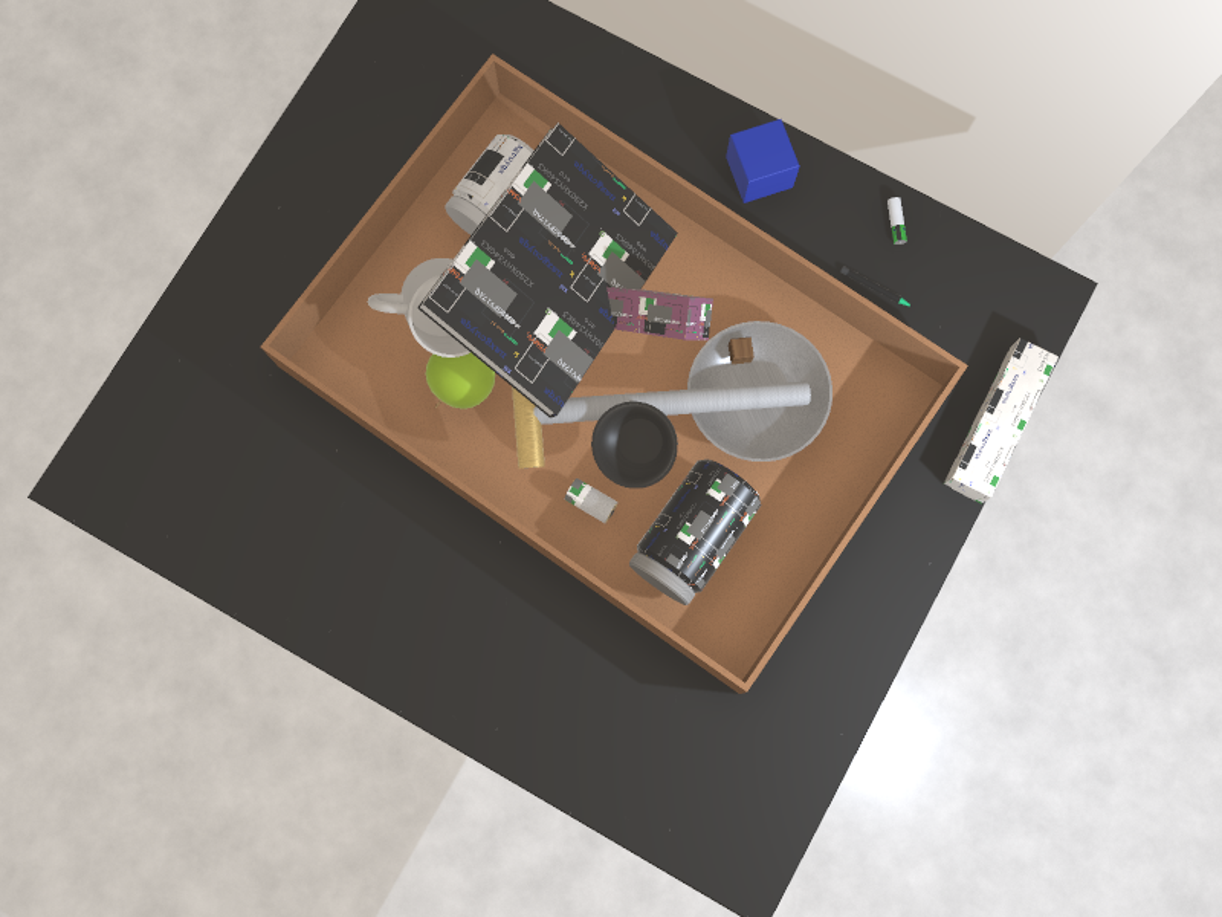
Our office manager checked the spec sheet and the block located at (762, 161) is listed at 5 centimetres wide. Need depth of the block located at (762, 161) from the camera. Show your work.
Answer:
Actual size ≈ 5.0 cm (from the question)
Edges: (732, 170), (792, 151)
Size in the image = √((792 − 732)² + (170 − 151)²) = 63 px
Focal length ≈ 1310 px
Depth = focal length × actual size ÷ size in the image = 1310 × 5.0 ÷ 63 = 104.0 cm
